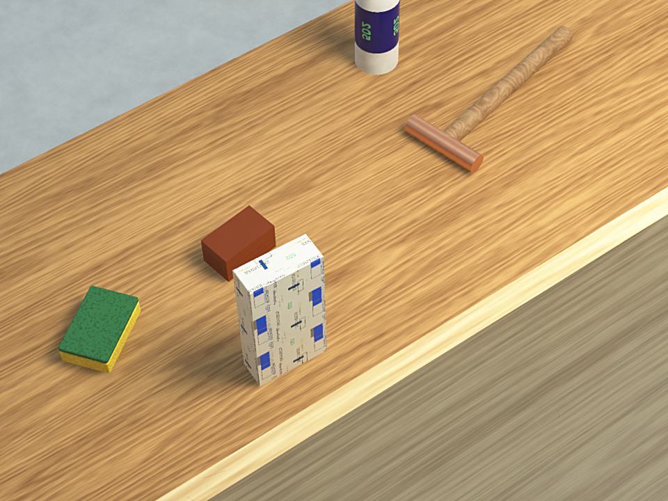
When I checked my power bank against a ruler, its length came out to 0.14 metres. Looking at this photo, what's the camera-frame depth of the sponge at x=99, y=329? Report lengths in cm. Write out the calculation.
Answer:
True size: about 9.9 cm
Opposite edges: (81, 365), (117, 292)
Size in the image = sqrt((117 - 81)^2 + (365 - 292)^2) = 81 px
Focal length: about 1380 px
Depth = focal length * true size / size in the image = 1380 * 9.9 / 81 = 168.7 cm
